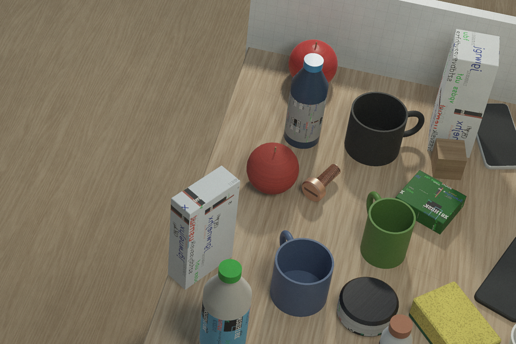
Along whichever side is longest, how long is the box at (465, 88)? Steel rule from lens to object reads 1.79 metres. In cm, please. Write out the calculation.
Depth: about 179.0 cm (from the question)
Edge pixels: (451, 139), (481, 33)
Apparent size = sqrt((481 - 451)^2 + (139 - 33)^2) = 110 px
Focal length: about 1140 px
True size = depth * apparent size / focal length = 179.0 * 110 / 1140 = 17.3 cm
